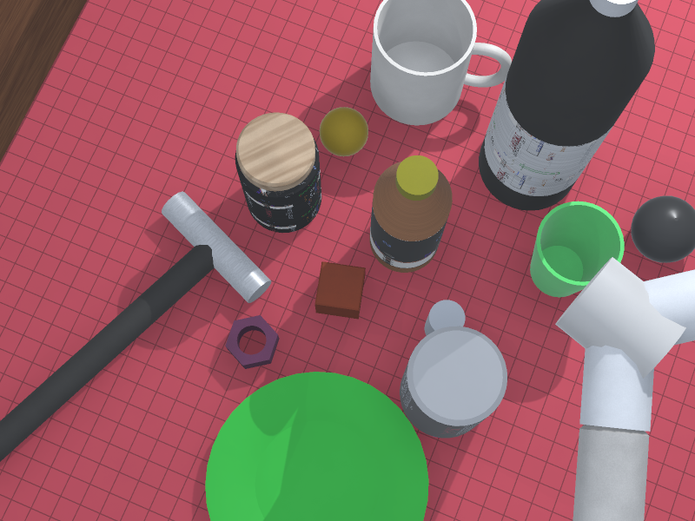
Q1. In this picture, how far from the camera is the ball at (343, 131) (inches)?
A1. 34.1

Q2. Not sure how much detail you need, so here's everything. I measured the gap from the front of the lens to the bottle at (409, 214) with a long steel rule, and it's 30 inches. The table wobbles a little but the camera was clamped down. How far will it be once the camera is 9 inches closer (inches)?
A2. 21

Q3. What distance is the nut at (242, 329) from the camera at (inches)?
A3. 33.9

